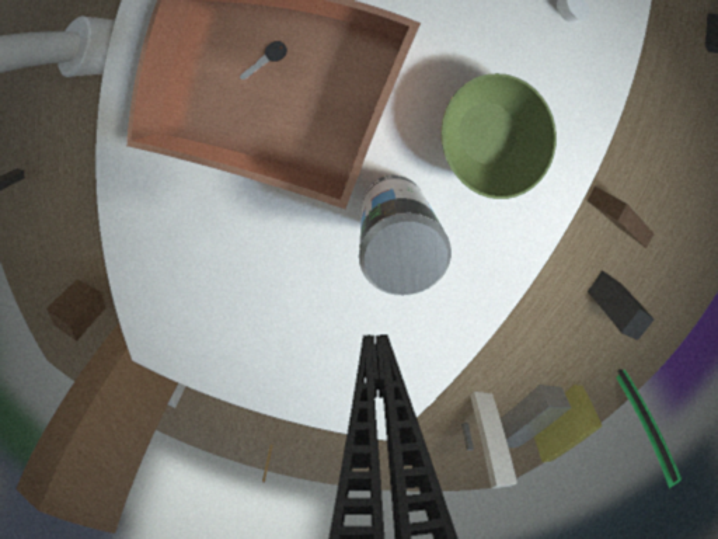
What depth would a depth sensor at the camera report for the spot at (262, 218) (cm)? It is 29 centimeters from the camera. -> 29
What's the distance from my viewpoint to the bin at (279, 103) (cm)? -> 22.5
